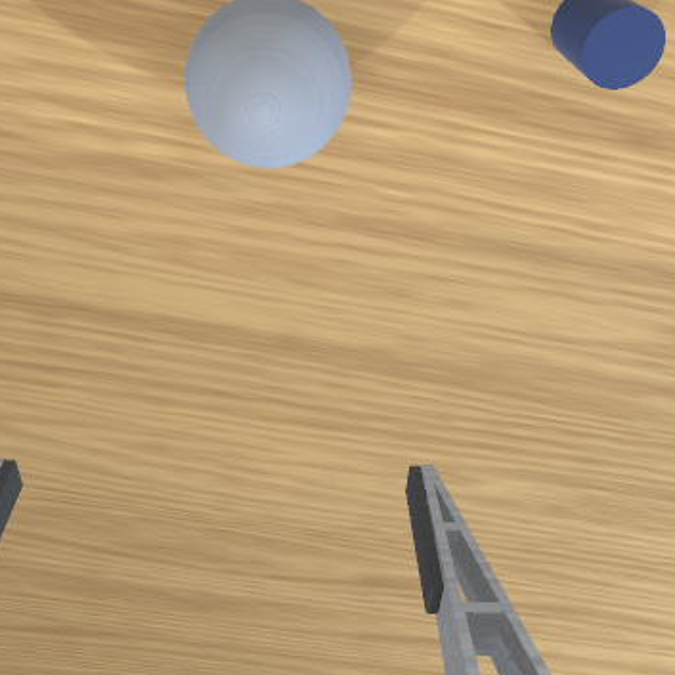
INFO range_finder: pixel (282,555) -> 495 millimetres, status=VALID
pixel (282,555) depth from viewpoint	495 millimetres
